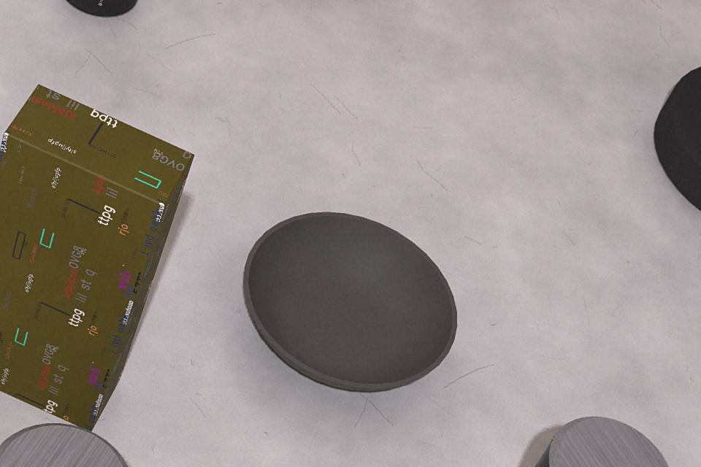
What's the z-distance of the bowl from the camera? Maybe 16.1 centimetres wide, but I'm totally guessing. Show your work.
Real size ≈ 12.6 cm
Edges: (250, 252), (448, 351)
Size in the image = √((448 − 250)² + (351 − 252)²) = 221 px
Focal length ≈ 1890 px
Distance = focal length × real size / size in the image = 1890 × 12.6 / 221 = 107.8 cm
